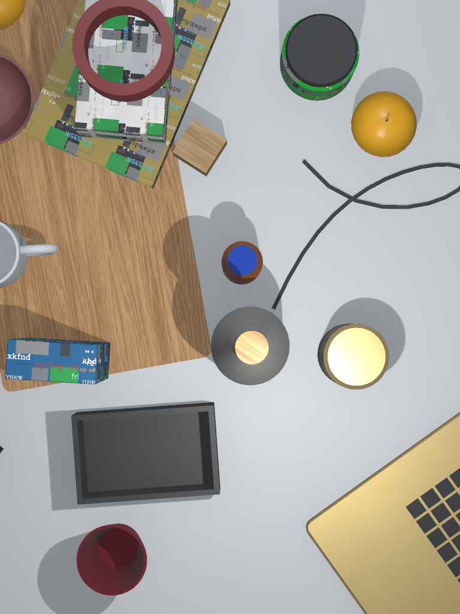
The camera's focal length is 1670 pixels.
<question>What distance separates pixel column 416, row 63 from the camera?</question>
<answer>It's roughly 180 cm from the lens.</answer>
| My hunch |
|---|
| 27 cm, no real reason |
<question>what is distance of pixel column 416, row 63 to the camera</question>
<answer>It's roughly 180 cm from the lens.</answer>
